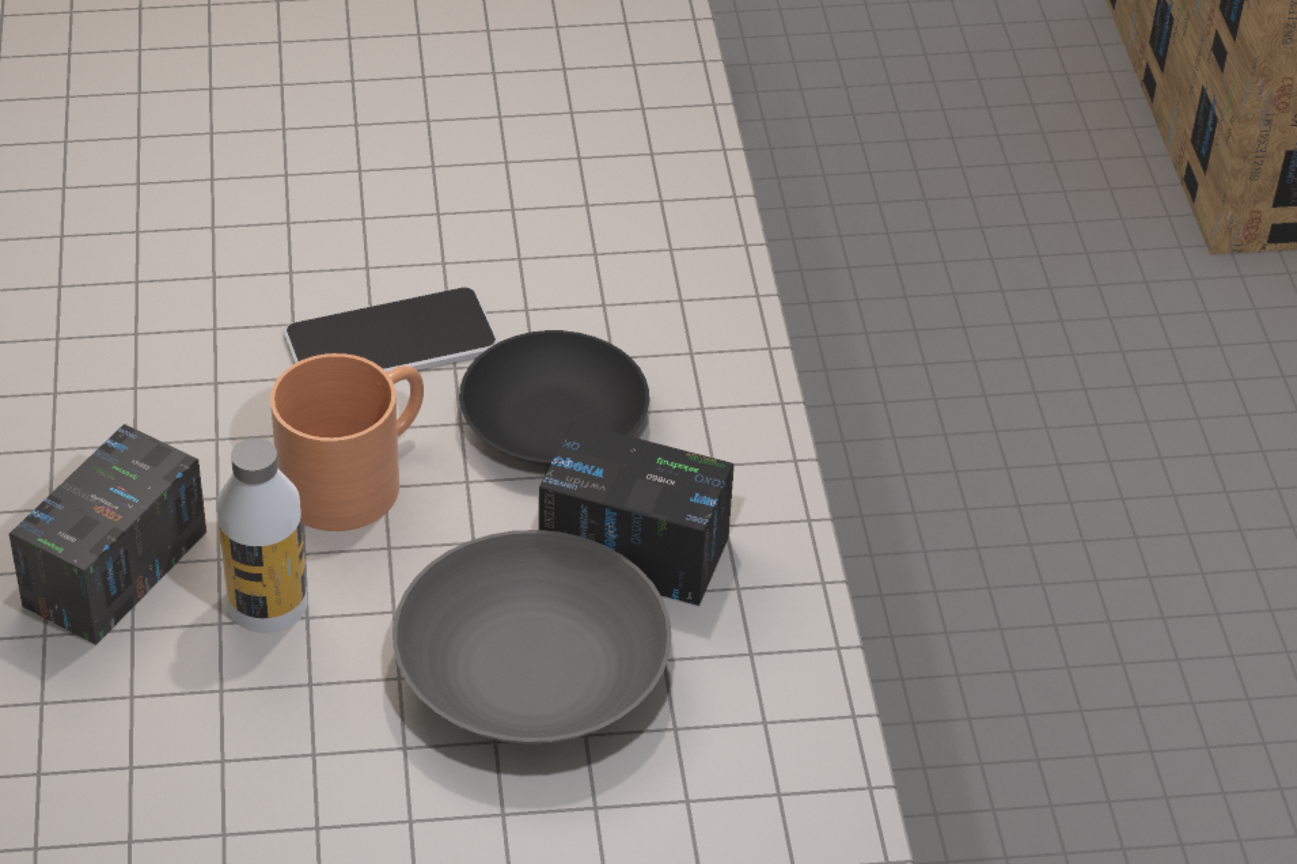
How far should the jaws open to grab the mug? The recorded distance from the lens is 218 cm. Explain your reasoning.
Depth ≈ 218.0 cm (as stated)
Endpoints: (273, 429), (397, 454)
Size in pixels = √((397 - 273)² + (454 - 429)²) = 126 px
Focal length ≈ 2780 px
True size = depth × size in pixels / focal length = 218.0 × 126 / 2780 = 9.9 cm
